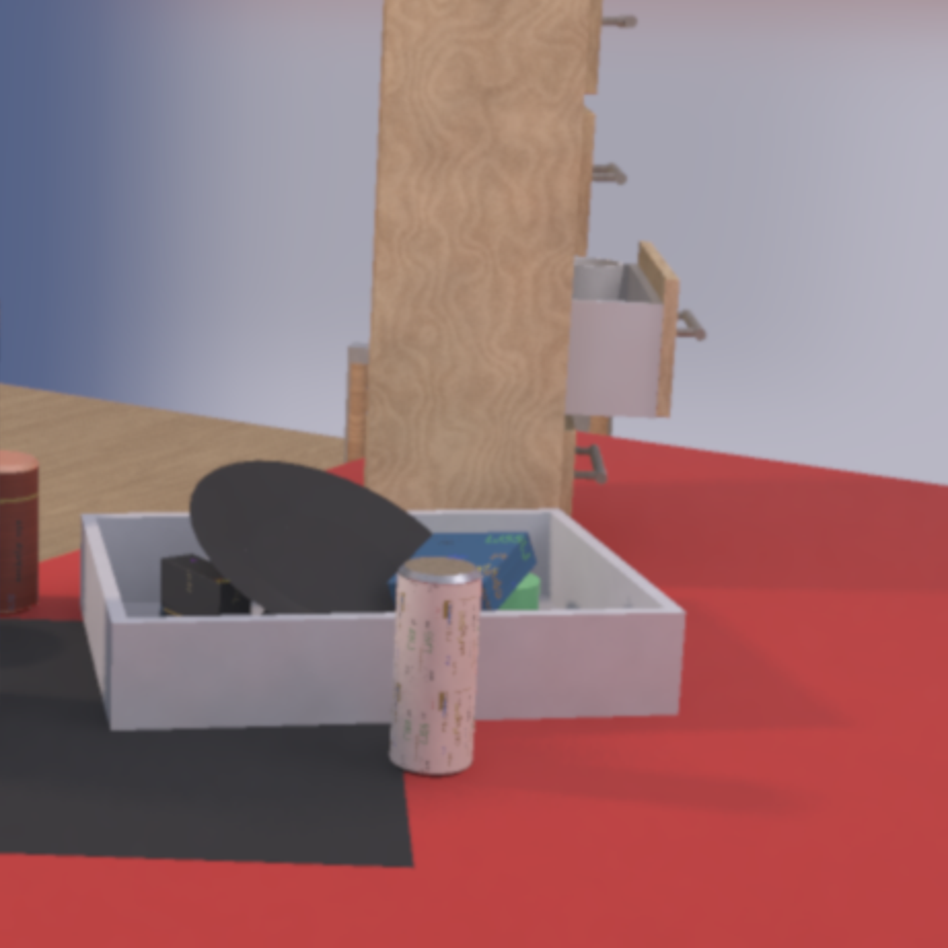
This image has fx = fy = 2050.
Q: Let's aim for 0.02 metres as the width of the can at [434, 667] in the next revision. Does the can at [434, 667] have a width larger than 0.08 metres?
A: nope
